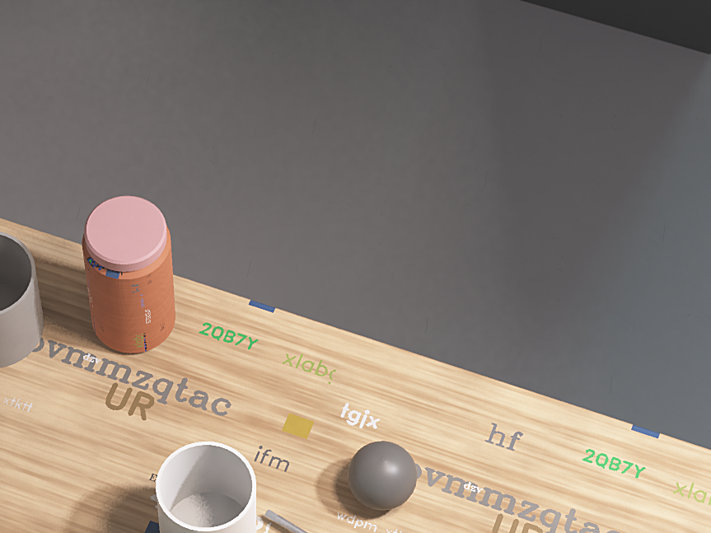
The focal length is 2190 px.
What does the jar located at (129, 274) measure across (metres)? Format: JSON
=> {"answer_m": 0.07}
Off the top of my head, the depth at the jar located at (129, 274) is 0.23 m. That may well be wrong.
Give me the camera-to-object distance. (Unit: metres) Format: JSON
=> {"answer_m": 1.78}
